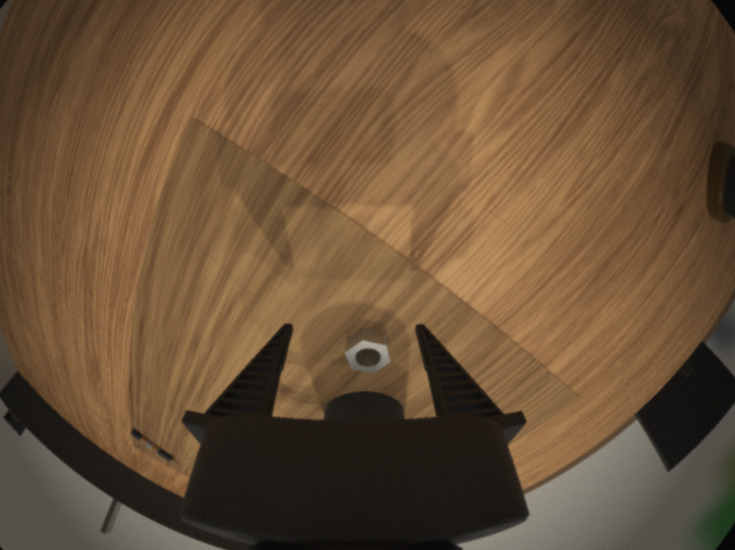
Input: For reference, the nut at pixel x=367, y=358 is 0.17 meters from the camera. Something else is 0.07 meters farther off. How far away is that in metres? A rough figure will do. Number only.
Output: 0.24
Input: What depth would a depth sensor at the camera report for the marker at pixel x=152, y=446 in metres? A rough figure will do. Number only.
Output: 0.26
